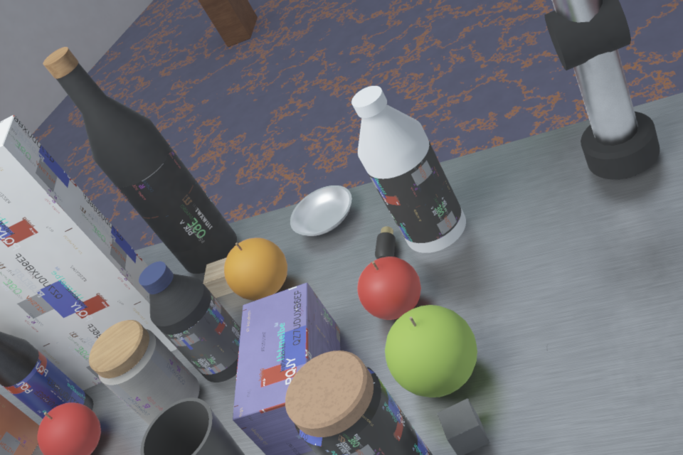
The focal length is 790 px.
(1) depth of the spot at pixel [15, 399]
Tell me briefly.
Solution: Estimated at 0.947 m.
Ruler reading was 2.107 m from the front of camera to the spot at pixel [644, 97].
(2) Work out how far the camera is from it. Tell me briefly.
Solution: Based on your figure, 2.107 m.
